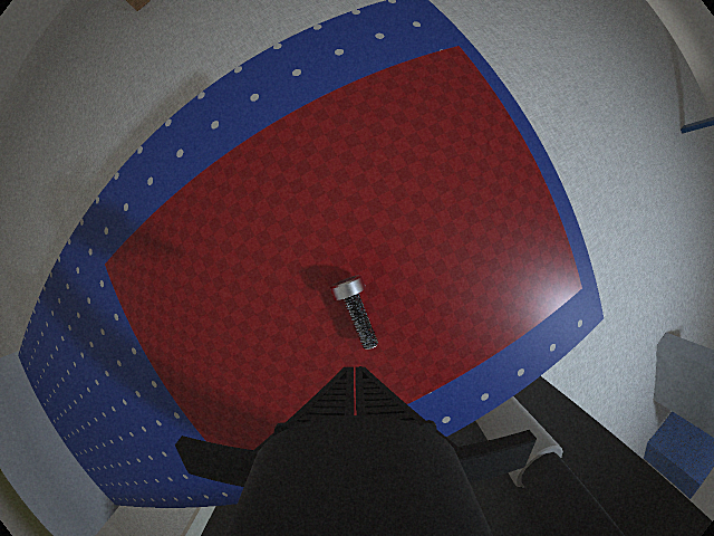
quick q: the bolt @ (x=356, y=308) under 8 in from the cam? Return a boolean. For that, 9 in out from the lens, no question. False
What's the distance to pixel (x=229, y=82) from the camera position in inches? 9
